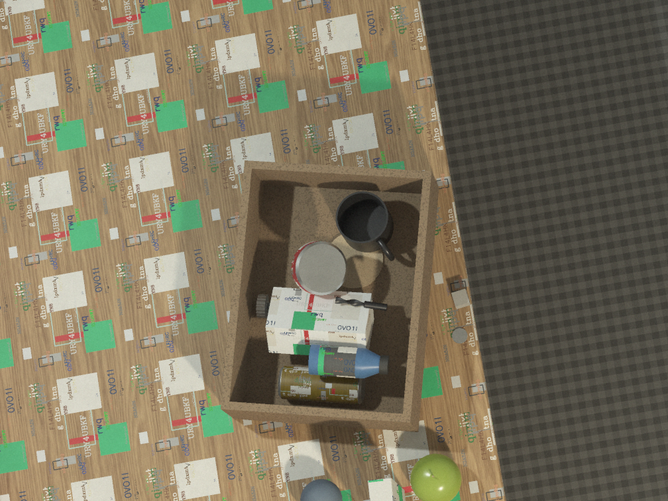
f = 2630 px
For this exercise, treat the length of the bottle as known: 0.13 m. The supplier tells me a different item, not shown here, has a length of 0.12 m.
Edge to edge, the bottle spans 0.05 m.
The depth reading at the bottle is 4.26 m.
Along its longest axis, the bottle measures 0.13 m.
